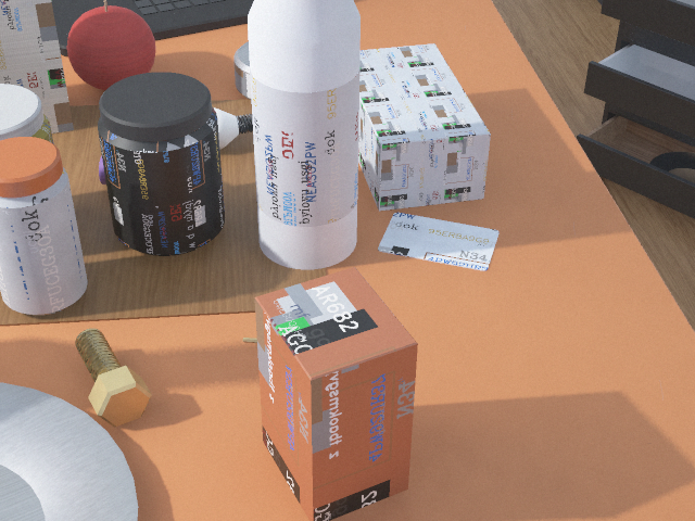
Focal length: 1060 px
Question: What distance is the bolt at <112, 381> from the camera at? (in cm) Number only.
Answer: 66

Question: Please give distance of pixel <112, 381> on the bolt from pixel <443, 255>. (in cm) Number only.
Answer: 28

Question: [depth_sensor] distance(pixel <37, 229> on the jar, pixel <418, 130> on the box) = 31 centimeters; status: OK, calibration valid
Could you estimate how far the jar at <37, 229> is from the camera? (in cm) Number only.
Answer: 71

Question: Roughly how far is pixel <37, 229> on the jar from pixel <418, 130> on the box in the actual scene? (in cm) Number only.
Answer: 31

